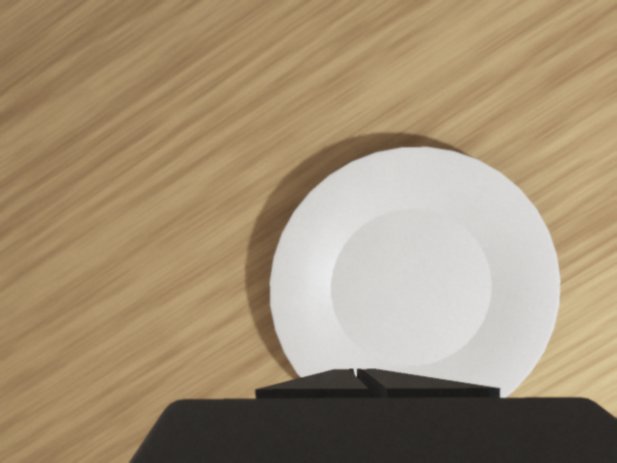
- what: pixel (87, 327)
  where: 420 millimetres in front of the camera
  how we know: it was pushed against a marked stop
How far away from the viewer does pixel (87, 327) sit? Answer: The stated value is 420 millimetres.
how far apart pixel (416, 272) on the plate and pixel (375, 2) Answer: I get 201 millimetres.
